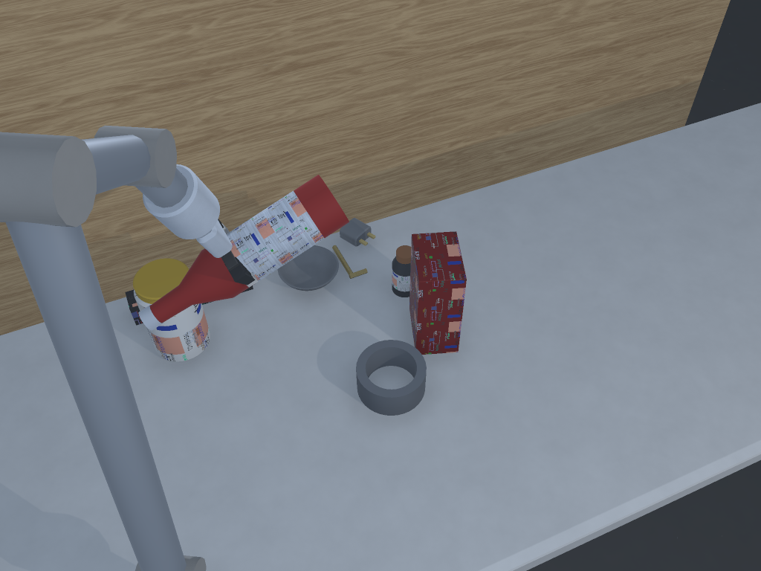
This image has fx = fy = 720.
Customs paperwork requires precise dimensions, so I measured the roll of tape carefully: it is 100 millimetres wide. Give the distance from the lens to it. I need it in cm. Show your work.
True span ≈ 10.0 cm (given)
Edges: (357, 377), (425, 377)
Apparent span = 425 − 357 = 68 px
Depth = focal length × true span / apparent span = 720 × 10.0 / 68 = 105.9 cm
